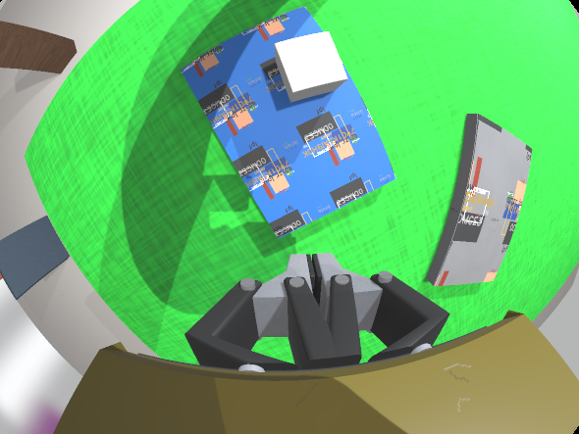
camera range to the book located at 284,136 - 16.7 centimeters.
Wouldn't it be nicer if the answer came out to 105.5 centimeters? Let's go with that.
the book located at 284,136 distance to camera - 16.7 centimeters.
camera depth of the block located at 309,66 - 11.7 centimeters.
